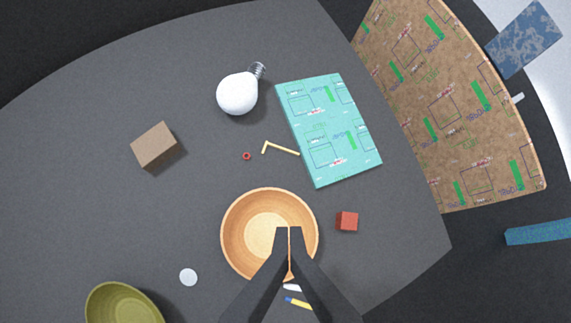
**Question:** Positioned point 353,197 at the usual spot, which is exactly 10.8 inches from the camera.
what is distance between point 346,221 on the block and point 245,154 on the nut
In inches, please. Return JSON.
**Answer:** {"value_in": 5.2}

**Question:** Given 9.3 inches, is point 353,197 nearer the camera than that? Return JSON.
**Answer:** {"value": false}

